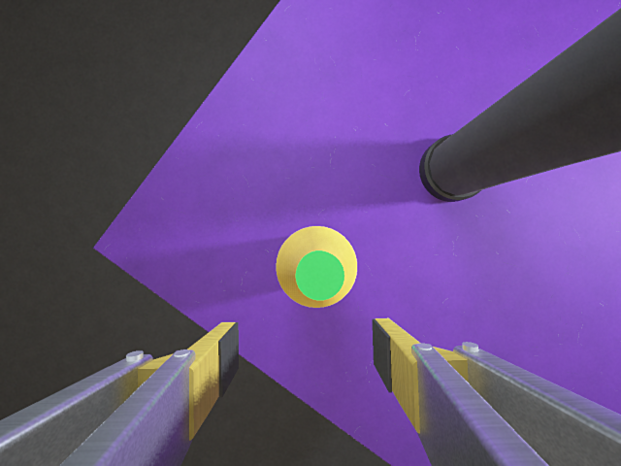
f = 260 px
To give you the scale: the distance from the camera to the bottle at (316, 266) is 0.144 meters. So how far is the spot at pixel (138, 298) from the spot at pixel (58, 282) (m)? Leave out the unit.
0.328
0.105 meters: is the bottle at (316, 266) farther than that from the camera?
Yes.
